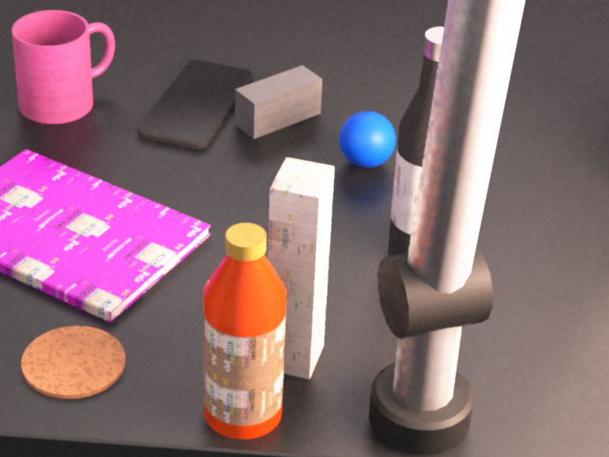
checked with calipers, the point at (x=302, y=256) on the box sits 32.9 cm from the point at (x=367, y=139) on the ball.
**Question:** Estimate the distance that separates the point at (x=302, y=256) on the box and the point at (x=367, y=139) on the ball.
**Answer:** Straight line: 32.9 cm.

